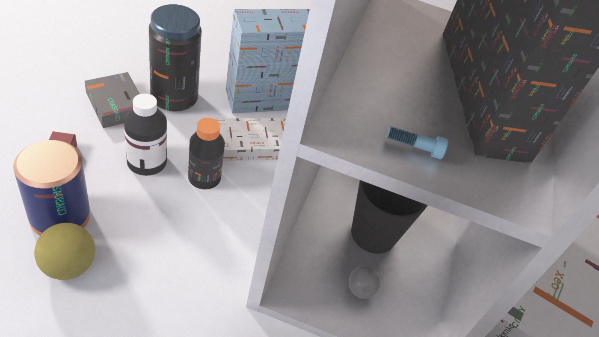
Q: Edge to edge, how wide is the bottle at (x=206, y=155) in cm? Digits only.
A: 4.5
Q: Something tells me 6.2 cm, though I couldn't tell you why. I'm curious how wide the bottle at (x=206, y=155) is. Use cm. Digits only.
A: 4.5
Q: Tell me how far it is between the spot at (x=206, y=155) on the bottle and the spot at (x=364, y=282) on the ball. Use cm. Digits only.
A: 26.4
